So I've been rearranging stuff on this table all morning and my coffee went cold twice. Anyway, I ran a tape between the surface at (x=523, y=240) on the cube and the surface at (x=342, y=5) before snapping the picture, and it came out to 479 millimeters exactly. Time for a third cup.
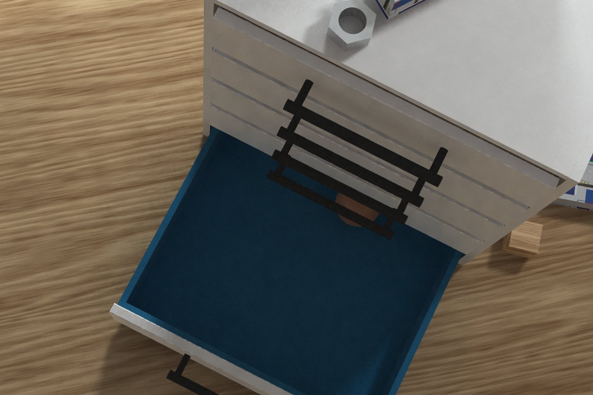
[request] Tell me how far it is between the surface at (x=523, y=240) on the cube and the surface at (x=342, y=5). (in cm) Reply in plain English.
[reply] From what you told me, 47.9 centimetres.
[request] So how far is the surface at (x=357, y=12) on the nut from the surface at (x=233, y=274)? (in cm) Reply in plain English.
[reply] 44.2 centimetres
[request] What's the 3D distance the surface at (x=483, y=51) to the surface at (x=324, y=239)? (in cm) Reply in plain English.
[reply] 41.5 centimetres
